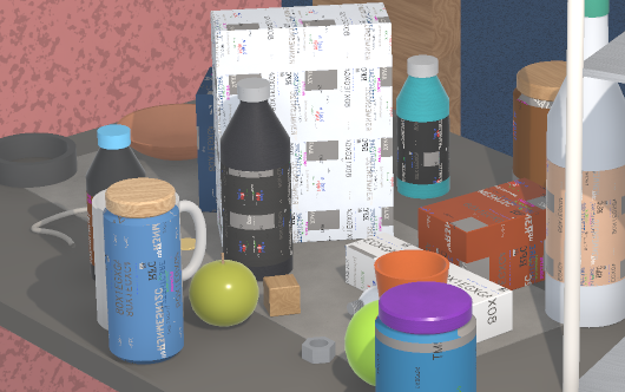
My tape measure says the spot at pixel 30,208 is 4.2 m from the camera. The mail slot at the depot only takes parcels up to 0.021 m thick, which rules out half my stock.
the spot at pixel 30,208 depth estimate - 4.2 m.
